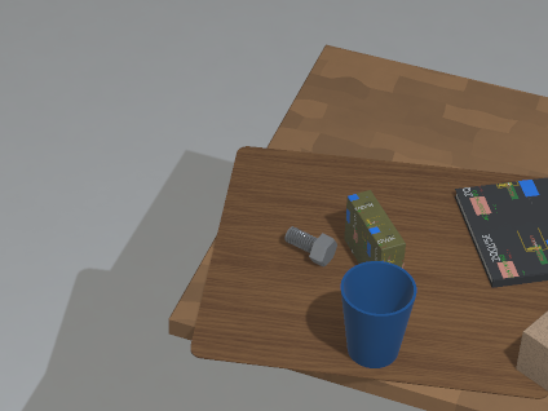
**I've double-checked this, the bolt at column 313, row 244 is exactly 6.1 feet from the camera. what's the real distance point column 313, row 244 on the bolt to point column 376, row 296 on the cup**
It comes to 0.4 feet.

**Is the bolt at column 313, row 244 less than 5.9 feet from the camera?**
No

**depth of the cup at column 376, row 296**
That's 5.8 feet.

